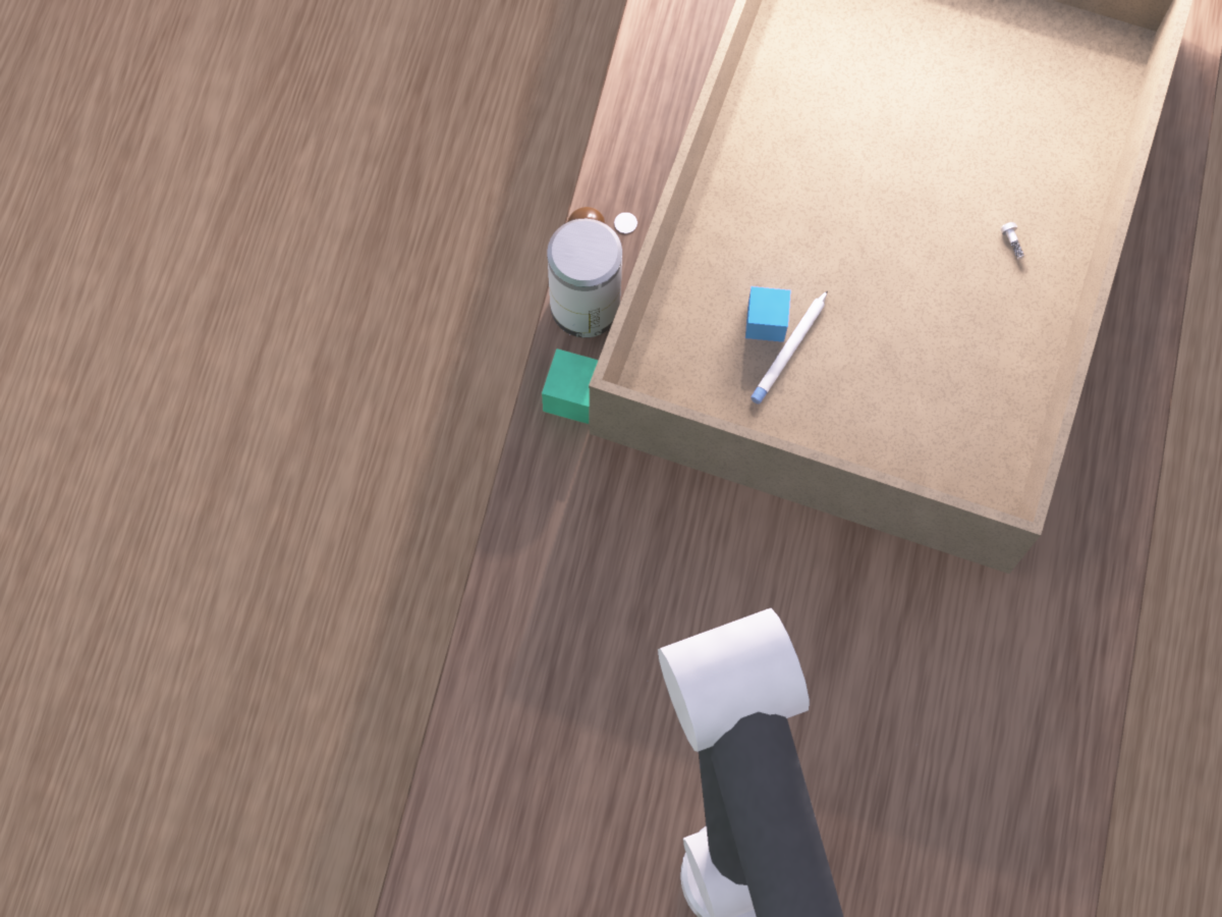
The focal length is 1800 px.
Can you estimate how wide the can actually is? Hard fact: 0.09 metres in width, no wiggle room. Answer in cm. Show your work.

Real span ≈ 9.0 cm (from the question)
So the width is 9.0 cm.
